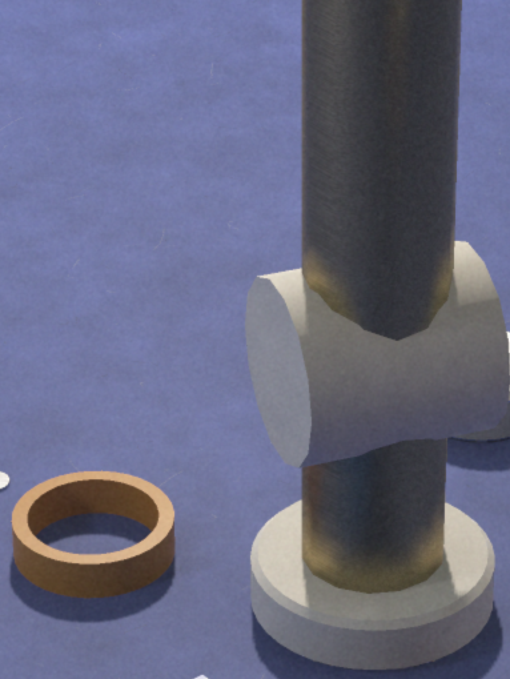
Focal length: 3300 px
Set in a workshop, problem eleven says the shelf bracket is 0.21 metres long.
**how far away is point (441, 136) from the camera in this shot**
1.68 metres

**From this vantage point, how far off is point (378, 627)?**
1.79 metres

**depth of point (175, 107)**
2.38 metres

